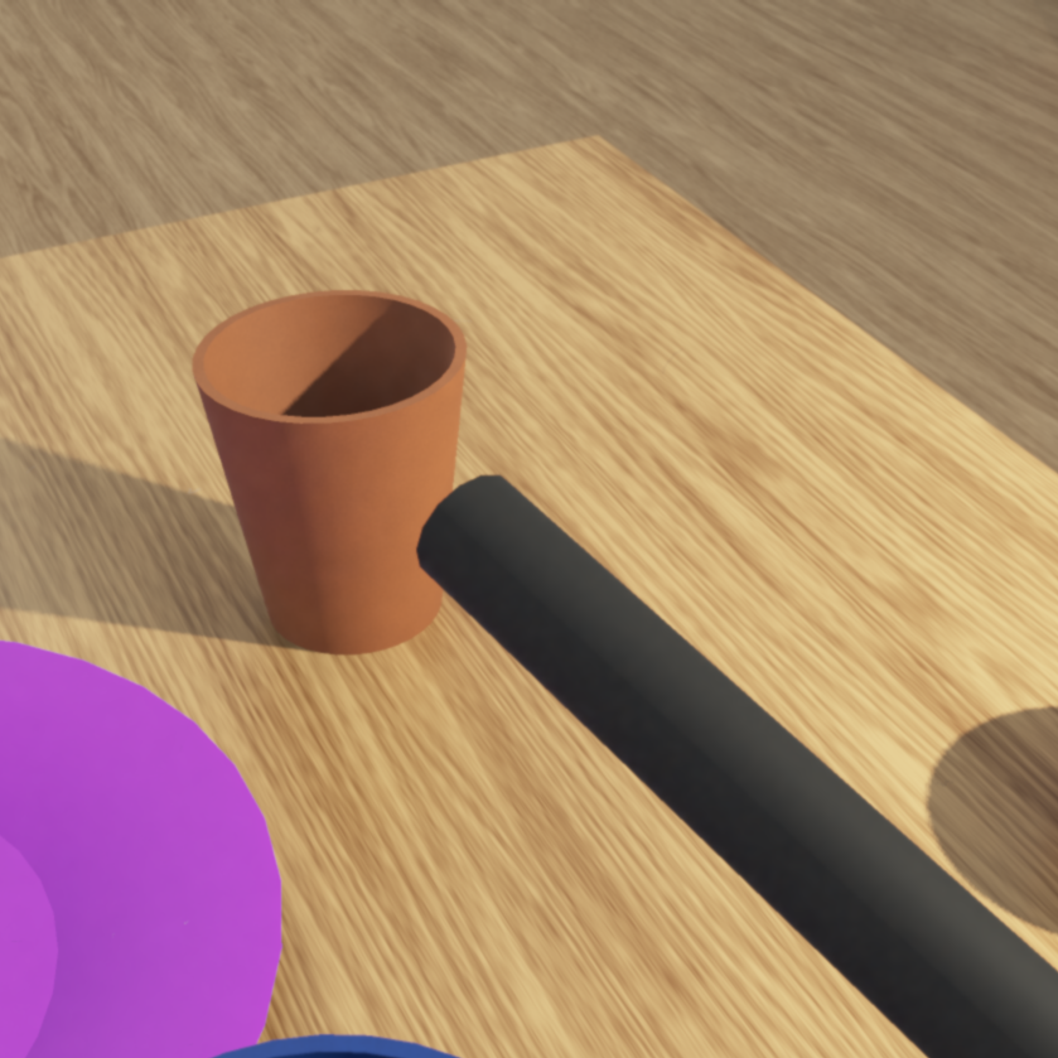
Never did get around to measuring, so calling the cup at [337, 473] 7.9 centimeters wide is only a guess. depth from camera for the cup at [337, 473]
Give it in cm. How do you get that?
True size ≈ 6.3 cm
Edge pixels: (233, 504), (457, 434)
Apparent size = √((457 − 233)² + (504 − 434)²) = 235 px
Focal length ≈ 1780 px
Distance = focal length × true size / apparent size = 1780 × 6.3 / 235 = 47.7 cm
